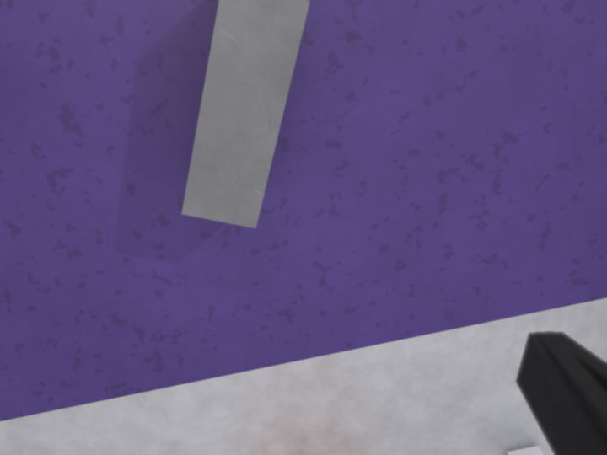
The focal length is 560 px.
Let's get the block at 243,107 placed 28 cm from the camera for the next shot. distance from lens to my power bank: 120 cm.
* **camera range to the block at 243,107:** 25 cm
